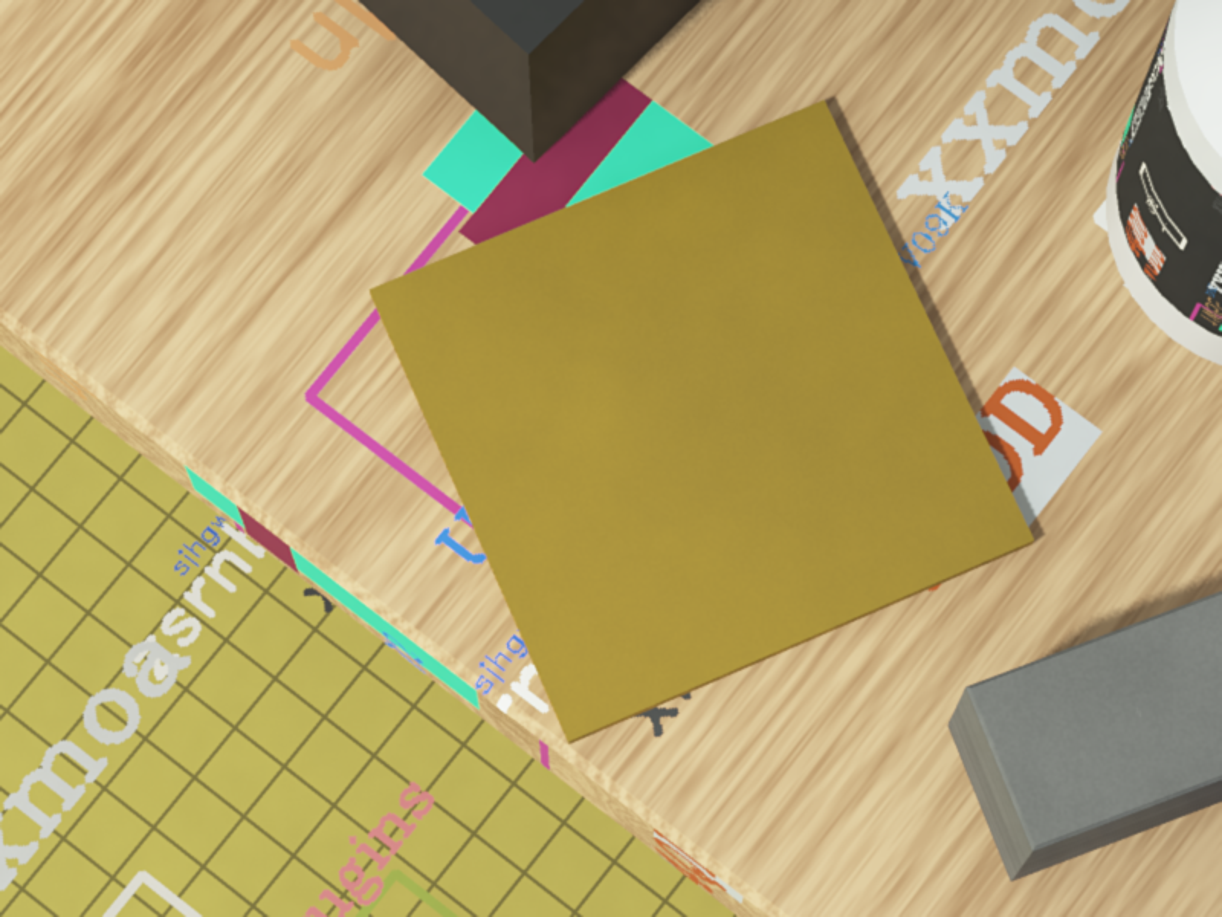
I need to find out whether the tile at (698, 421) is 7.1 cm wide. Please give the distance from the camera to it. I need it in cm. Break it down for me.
Physical size ≈ 9.0 cm
Edges: (469, 516), (928, 318)
Size in pixels = √((928 - 469)² + (516 - 318)²) = 500 px
Focal length ≈ 3900 px
Distance from the camera = focal length · physical size / size in pixels = 3900 · 9.0 / 500 = 70.2 cm
